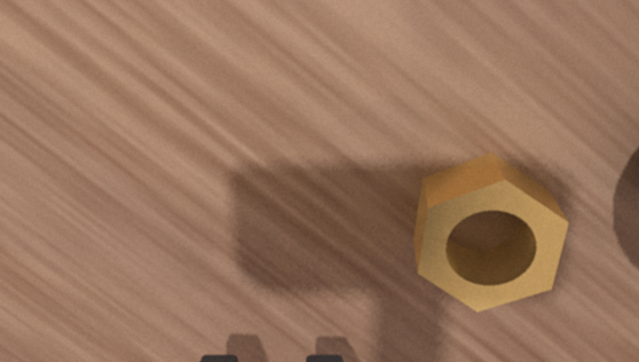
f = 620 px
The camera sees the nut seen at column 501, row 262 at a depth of 0.133 m.
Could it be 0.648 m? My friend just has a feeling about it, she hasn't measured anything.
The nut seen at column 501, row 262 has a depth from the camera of 0.133 m.
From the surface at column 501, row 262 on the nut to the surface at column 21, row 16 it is 0.112 m.
